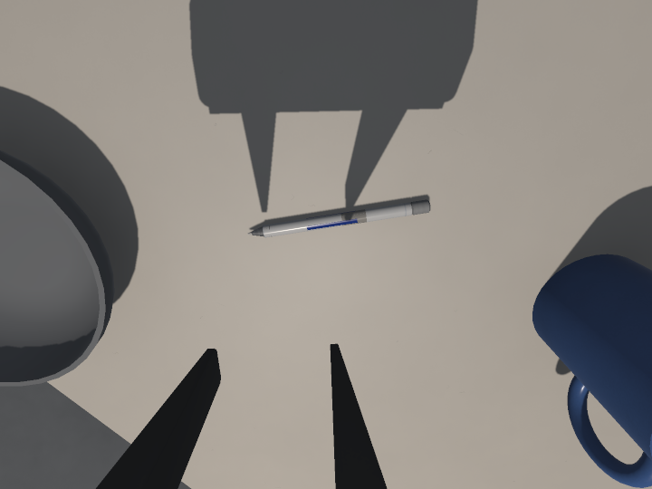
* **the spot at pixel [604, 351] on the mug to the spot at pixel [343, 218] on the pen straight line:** 14.1 cm
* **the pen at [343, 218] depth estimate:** 19 cm
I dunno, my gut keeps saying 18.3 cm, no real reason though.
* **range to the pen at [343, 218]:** 19 cm
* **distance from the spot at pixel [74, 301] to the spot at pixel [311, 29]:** 21 cm
